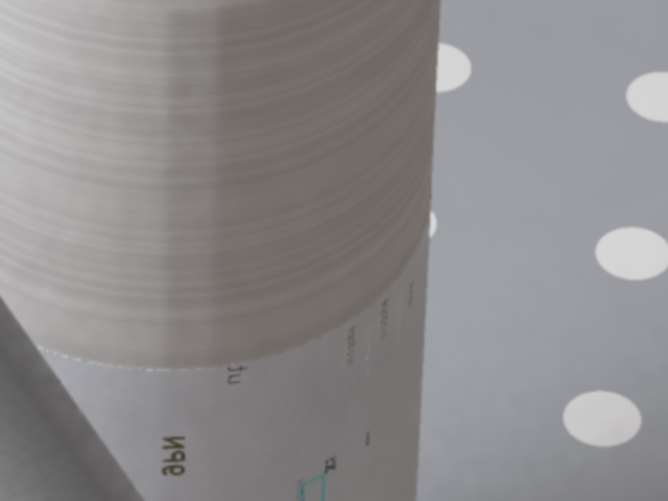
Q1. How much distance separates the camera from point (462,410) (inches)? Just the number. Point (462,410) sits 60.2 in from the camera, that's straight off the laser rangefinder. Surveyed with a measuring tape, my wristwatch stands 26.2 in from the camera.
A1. 60.2

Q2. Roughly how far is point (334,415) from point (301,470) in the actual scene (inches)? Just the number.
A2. 0.5

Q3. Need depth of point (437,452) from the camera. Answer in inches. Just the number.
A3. 59.8

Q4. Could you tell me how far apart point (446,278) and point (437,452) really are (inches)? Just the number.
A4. 2.3

